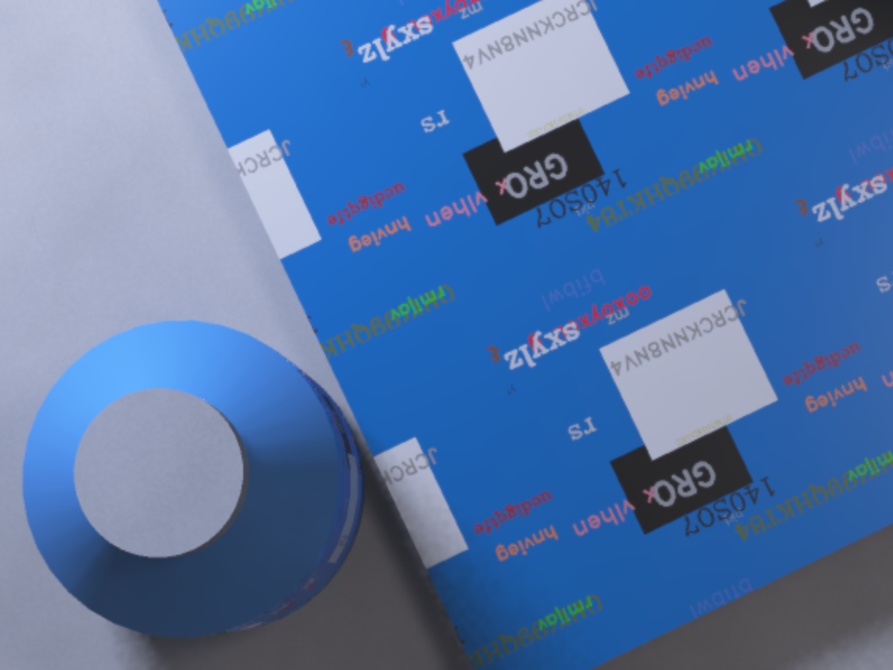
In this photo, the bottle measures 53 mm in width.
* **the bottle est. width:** 53 mm
